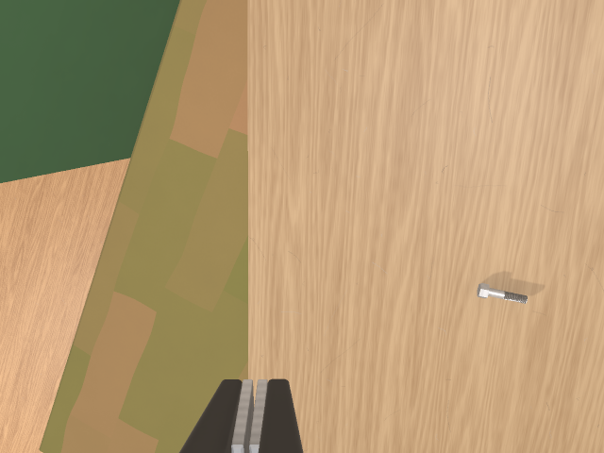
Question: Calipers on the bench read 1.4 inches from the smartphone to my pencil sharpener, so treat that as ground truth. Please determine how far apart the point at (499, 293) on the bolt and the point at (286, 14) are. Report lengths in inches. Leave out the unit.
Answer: 6.2

